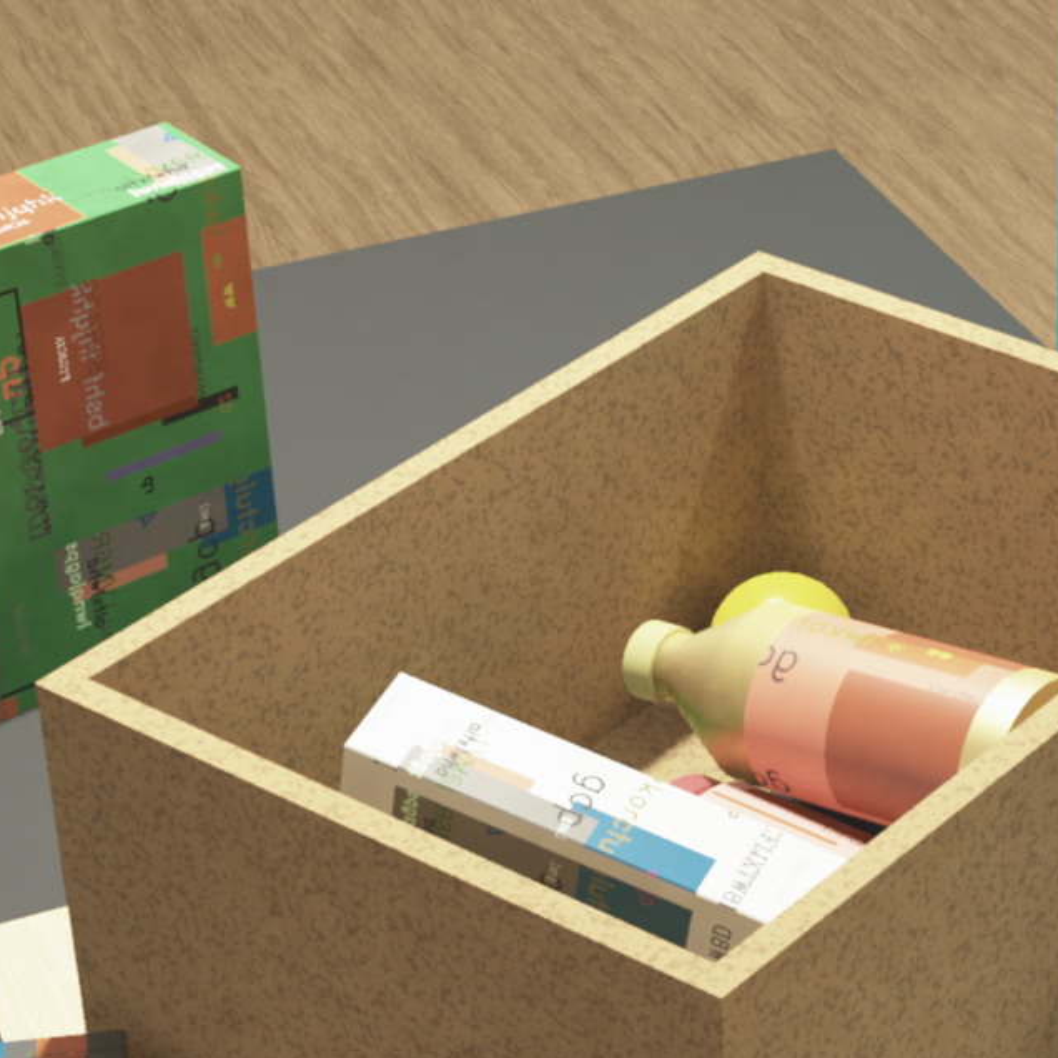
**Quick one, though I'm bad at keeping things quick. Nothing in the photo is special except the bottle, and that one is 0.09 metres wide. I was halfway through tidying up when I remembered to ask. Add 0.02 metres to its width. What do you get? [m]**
0.11 metres

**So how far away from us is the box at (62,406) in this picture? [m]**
2.16 metres

